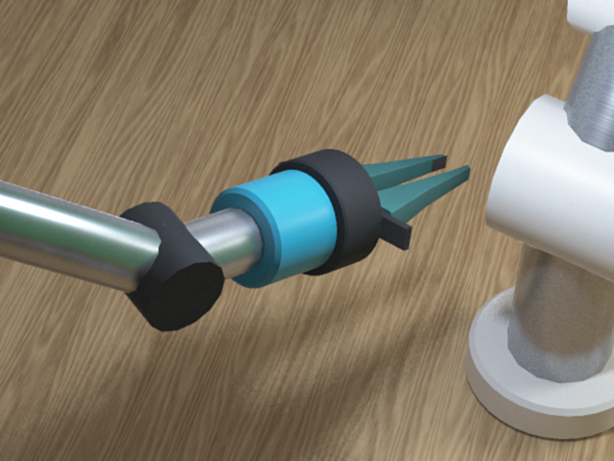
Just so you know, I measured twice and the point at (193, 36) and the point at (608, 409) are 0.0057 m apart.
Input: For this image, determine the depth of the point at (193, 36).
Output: 1.93 m from the camera.
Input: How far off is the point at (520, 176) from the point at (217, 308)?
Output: 0.32 m or so.
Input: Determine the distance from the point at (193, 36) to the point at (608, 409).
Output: It looks closer to 0.56 m, so I'd double-check that 0.0057 m.
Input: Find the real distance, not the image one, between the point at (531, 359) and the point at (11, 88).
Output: Estimated: 0.55 m.
